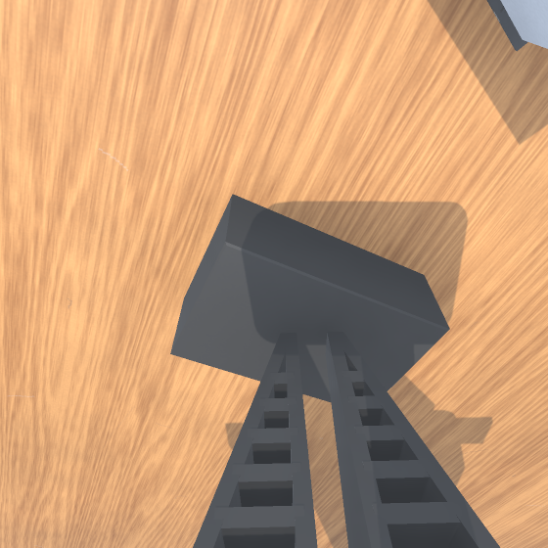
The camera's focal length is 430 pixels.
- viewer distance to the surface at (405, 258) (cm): 14.2
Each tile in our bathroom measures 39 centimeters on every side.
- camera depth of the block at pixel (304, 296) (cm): 11.6
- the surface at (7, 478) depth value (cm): 22.4
